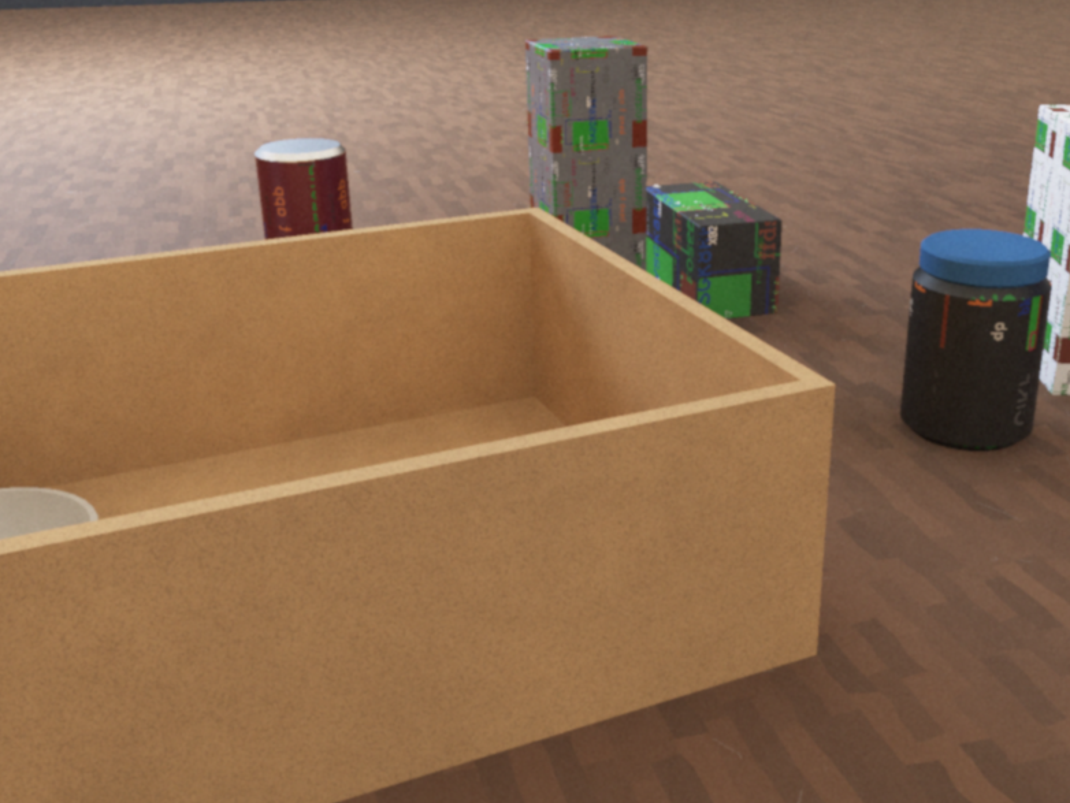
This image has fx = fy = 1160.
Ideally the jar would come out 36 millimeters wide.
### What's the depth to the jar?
around 617 millimeters

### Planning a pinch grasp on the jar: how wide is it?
around 71 millimeters

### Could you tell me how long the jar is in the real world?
around 122 millimeters

